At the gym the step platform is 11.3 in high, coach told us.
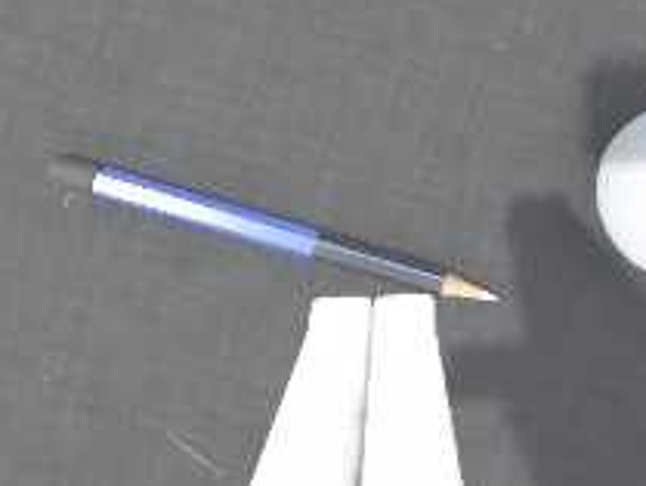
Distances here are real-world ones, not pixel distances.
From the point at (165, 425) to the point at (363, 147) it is 4.4 in.
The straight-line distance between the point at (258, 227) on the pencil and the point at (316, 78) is 2.1 in.
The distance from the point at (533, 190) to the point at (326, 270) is 3 in.
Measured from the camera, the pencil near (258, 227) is 8.7 in away.
